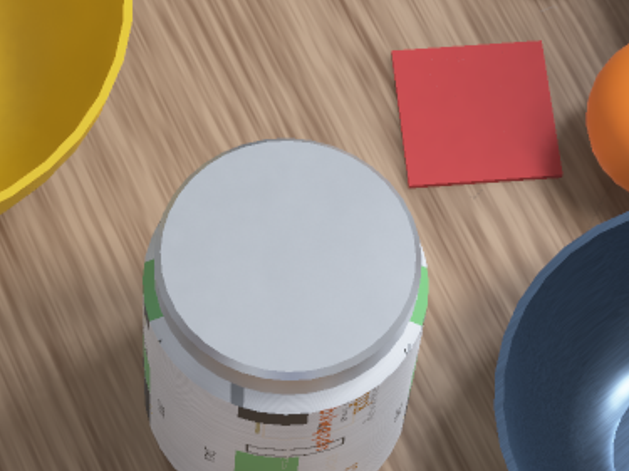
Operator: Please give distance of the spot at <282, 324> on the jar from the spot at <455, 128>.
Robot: From the spot at <282, 324> on the jar to the spot at <455, 128> it is 7.1 inches.
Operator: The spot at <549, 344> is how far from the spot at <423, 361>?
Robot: The 3D distance between the spot at <423, 361> and the spot at <549, 344> comes to 1.9 inches.
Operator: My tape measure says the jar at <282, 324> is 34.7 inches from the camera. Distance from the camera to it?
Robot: Measured from the camera, the jar at <282, 324> is 34.7 inches away.
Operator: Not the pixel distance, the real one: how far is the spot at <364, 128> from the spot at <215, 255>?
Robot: Measured in 3D, the distance from the spot at <364, 128> to the spot at <215, 255> is 6.4 inches.
